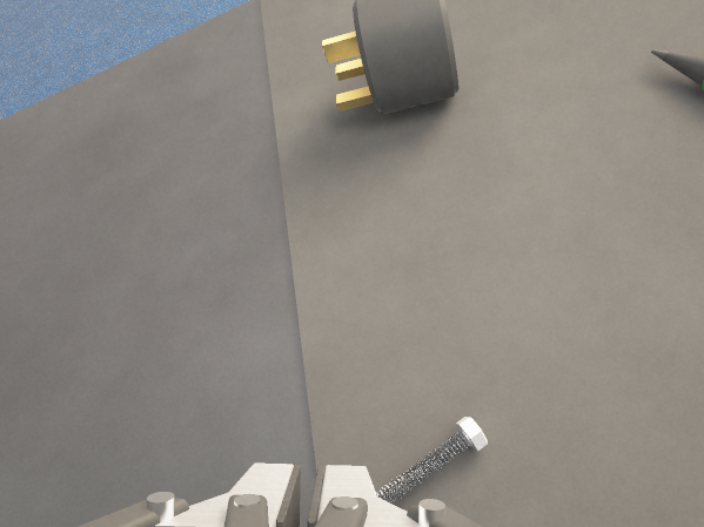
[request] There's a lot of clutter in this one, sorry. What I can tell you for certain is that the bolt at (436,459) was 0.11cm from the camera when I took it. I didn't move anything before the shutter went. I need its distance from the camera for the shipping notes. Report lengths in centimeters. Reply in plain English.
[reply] 0.11cm can't be right. It looks like about 13.4cm.
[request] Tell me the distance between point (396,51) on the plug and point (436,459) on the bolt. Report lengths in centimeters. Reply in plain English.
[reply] Just about 14.2cm.
